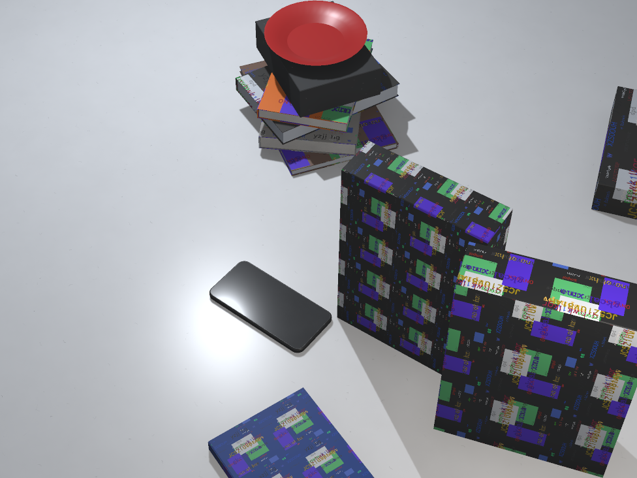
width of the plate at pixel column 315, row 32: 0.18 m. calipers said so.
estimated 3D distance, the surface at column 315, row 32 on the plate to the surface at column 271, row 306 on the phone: 0.52 m
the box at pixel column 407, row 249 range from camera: 1.56 m
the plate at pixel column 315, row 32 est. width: 0.18 m
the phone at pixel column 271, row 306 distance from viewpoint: 1.78 m
